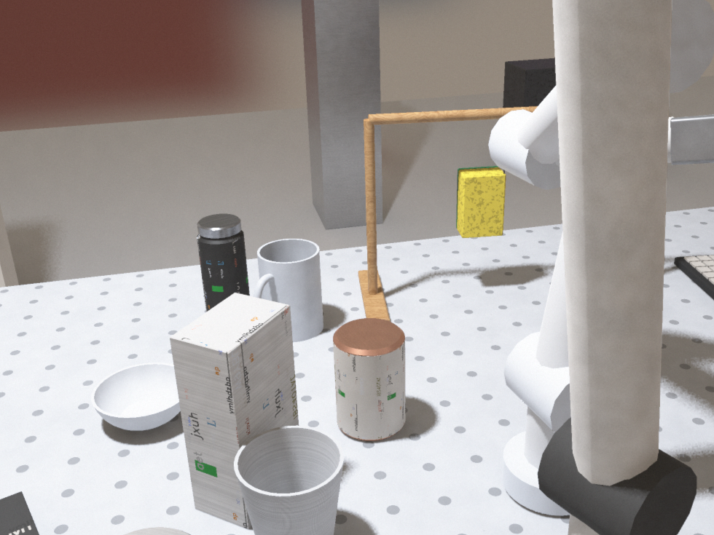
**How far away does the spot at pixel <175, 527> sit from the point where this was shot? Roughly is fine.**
0.7 m

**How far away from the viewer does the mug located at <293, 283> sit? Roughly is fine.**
0.96 m

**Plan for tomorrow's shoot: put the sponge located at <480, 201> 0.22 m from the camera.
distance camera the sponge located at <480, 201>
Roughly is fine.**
1.04 m

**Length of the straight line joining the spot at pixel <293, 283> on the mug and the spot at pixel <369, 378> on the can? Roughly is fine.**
0.23 m

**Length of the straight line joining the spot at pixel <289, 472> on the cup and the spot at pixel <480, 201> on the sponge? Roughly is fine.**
0.5 m

